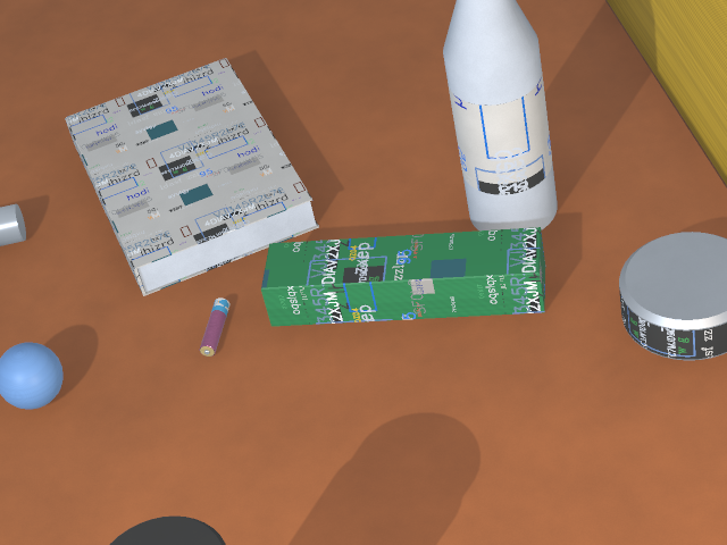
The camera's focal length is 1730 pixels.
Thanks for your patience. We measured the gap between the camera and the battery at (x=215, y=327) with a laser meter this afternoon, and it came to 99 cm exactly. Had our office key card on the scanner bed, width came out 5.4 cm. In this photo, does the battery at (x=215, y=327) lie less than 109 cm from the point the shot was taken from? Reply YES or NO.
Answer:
YES
